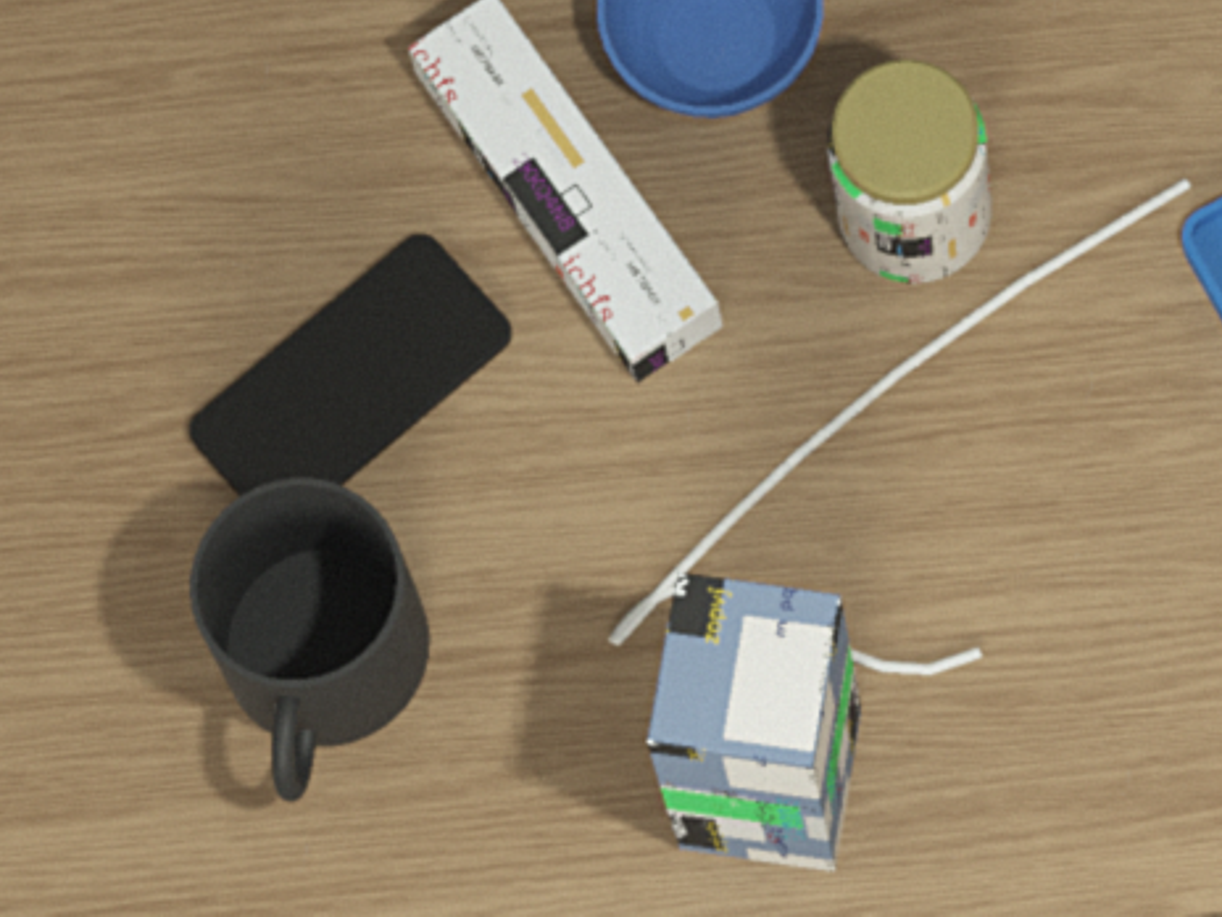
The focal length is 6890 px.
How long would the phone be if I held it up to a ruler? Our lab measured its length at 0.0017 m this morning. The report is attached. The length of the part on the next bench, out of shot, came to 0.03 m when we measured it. 0.0017 m can't be right. It looks like about 0.14 m.
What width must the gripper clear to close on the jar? Around 0.07 m, I'd say.
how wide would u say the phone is Somewhere near 0.07 m.
